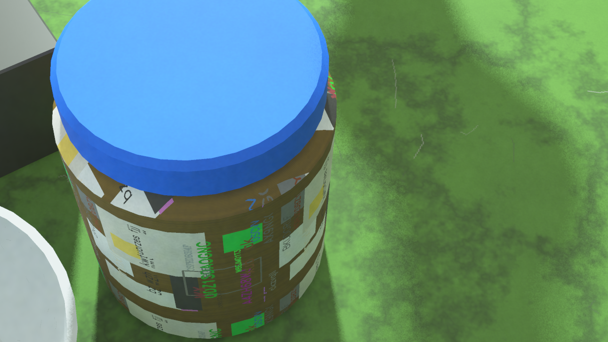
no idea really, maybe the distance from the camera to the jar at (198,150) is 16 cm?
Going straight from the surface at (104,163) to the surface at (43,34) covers 10.2 cm.
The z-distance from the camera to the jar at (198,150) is 20.7 cm.
